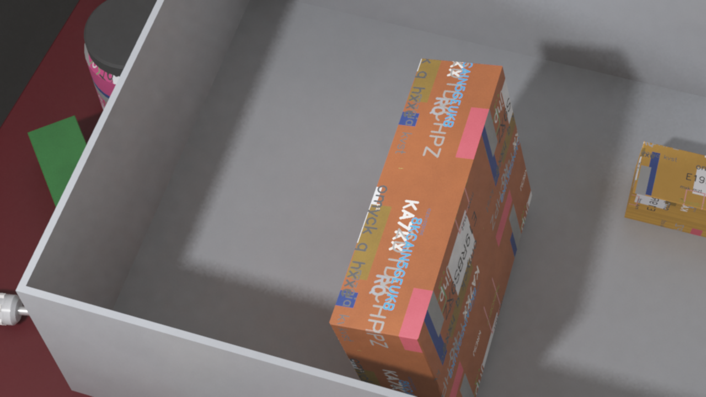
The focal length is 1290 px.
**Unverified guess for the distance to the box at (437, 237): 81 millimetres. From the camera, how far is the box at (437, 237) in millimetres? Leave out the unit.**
823

